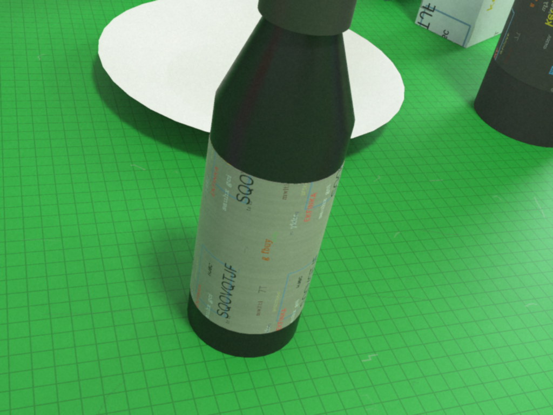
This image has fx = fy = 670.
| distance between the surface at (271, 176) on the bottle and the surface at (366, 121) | 204 millimeters. |
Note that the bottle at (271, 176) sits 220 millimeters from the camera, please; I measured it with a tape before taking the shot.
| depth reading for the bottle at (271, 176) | 220 millimeters. |
